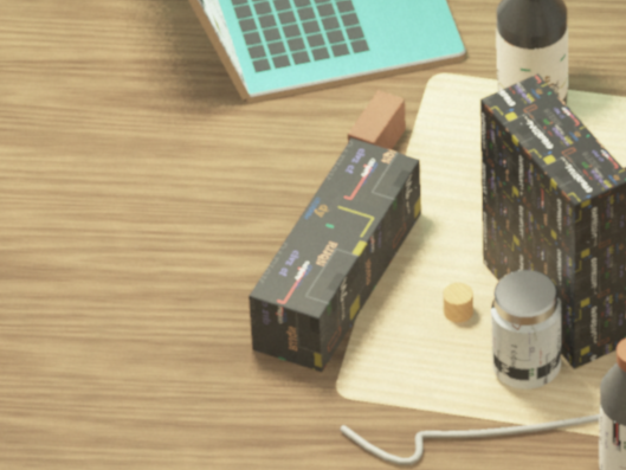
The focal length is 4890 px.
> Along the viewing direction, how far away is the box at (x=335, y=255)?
4.33 metres
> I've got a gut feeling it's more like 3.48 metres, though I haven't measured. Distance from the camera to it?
4.33 metres
